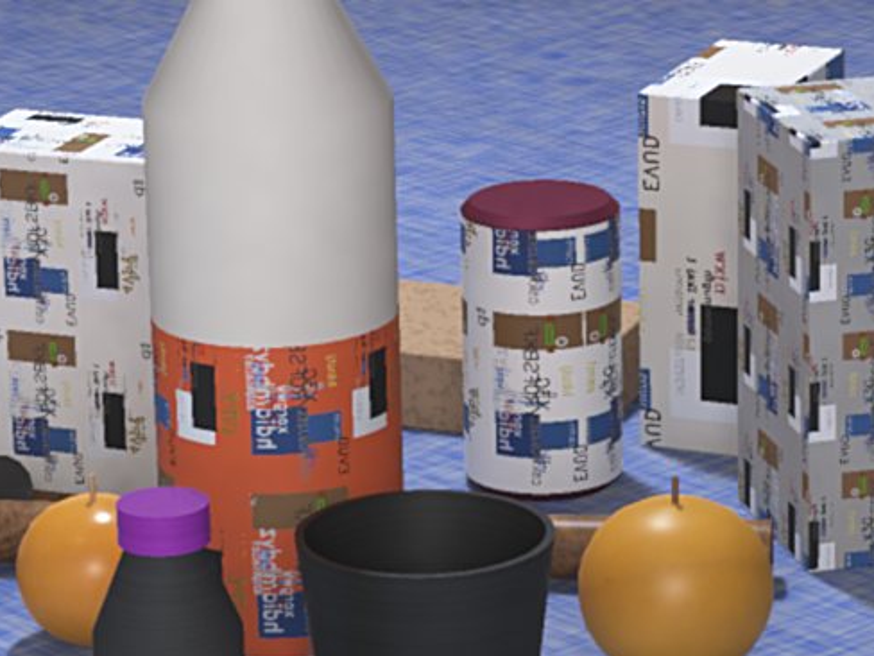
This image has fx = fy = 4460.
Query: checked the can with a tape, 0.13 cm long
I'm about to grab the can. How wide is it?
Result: 0.06m.
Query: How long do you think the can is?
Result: That 0.13 cm doesn't fit this picture. I'd estimate 0.13m.
